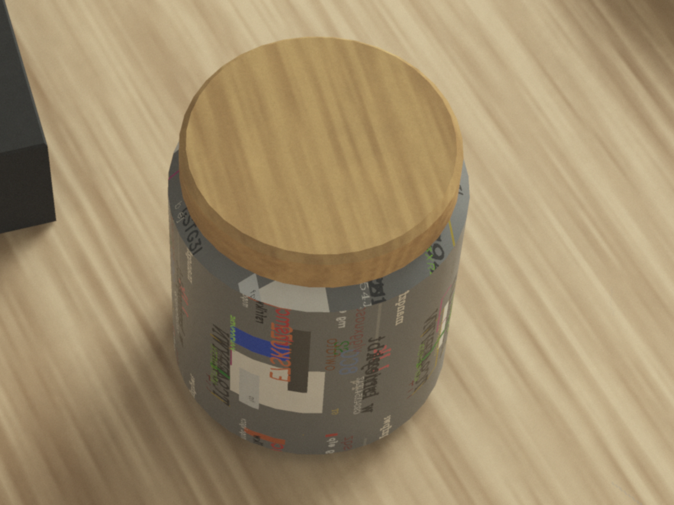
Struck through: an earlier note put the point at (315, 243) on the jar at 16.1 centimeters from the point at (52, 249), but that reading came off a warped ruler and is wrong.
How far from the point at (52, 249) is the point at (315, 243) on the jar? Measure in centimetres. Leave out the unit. 15
